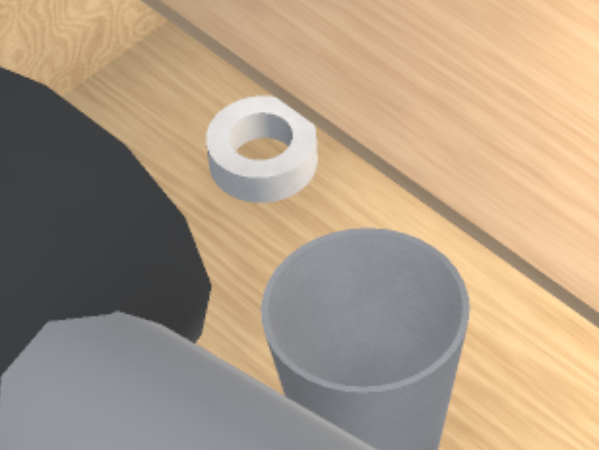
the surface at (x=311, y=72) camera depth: 108.8 cm.
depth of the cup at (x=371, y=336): 112 cm.
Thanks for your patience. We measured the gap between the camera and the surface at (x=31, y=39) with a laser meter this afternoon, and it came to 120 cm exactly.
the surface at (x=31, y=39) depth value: 120 cm.
